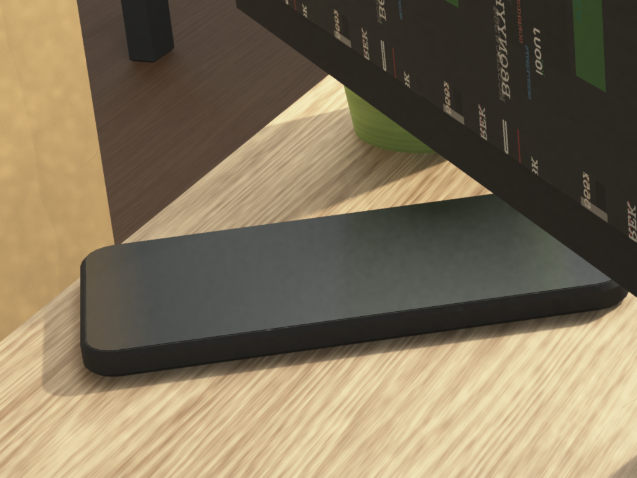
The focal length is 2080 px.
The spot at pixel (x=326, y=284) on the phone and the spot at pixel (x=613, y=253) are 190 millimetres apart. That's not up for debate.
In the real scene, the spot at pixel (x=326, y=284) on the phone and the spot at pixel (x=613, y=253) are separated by 190 millimetres, point to point.
